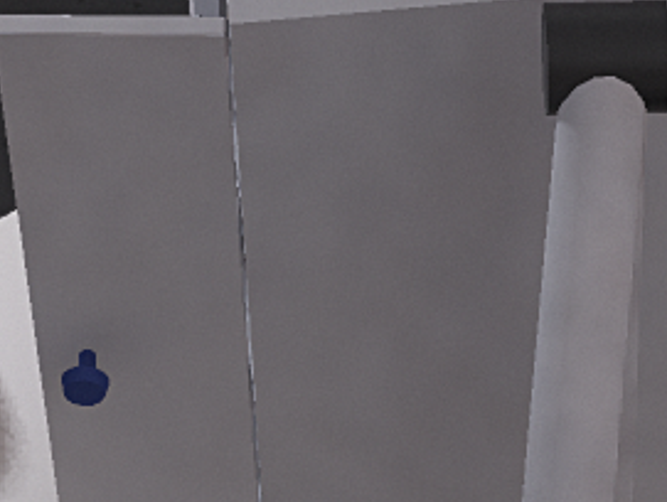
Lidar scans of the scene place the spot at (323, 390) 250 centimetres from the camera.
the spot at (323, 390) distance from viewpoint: 250 centimetres.
